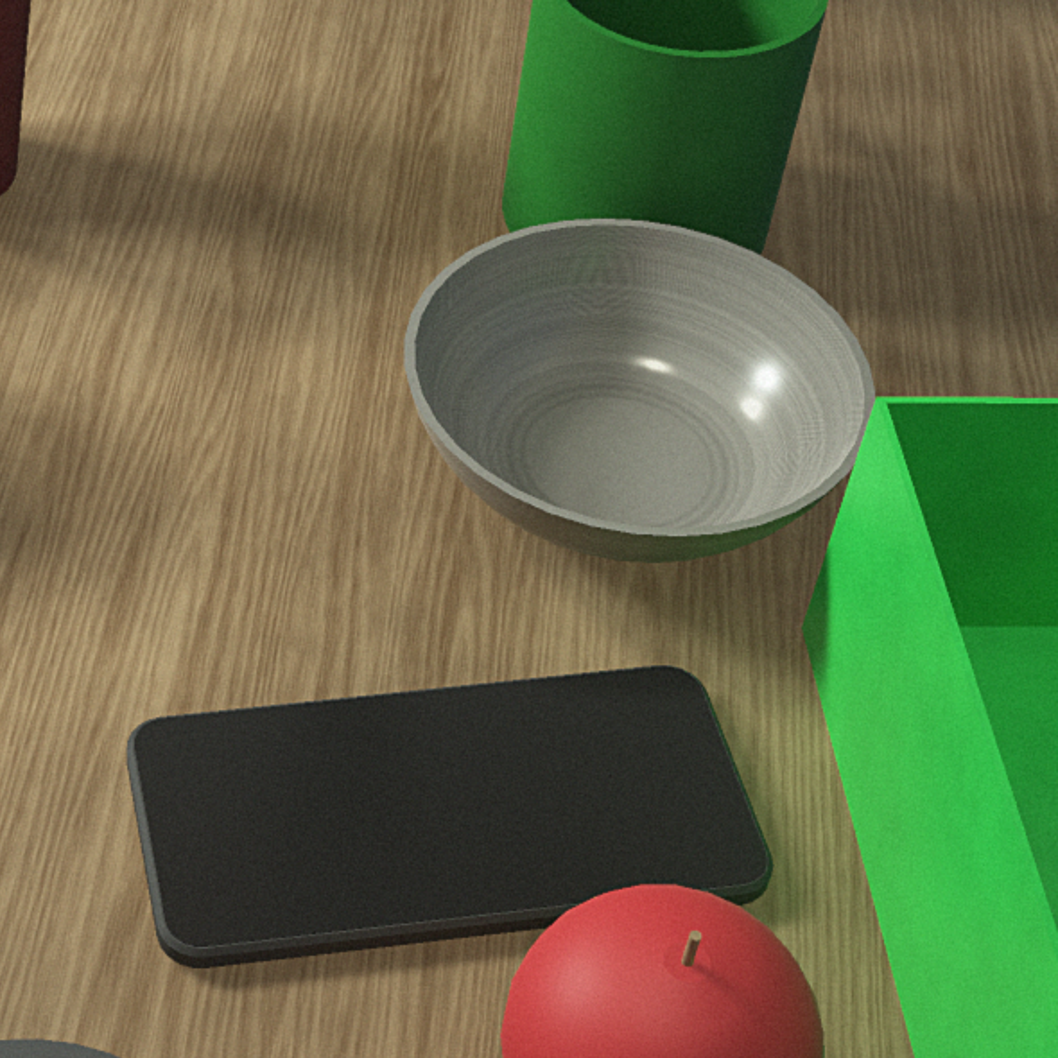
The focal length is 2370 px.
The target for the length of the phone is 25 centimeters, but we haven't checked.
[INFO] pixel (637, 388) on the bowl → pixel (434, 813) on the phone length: 18 centimeters
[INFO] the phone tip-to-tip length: 16 centimeters
